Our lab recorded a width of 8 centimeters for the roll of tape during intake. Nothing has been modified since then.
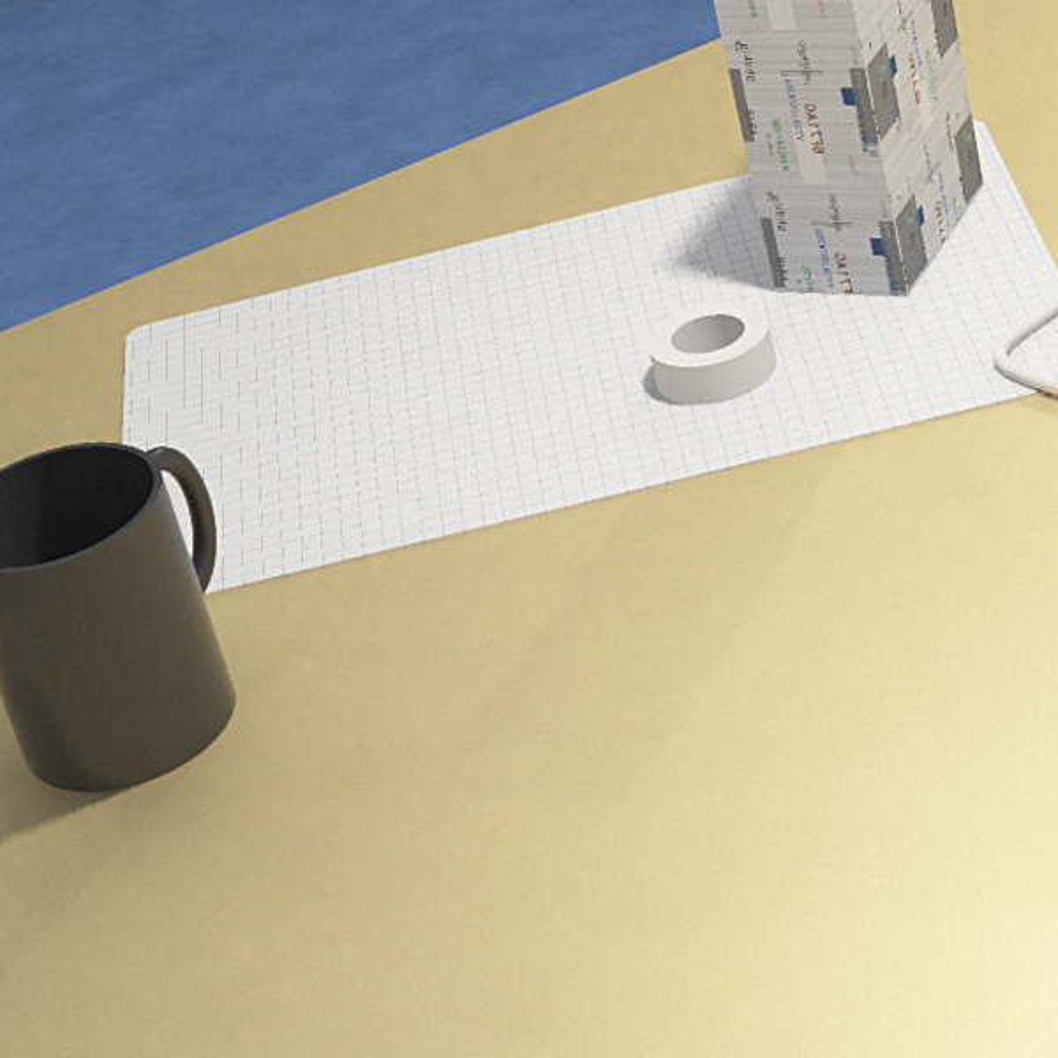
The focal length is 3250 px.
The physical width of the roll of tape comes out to 8 centimeters.
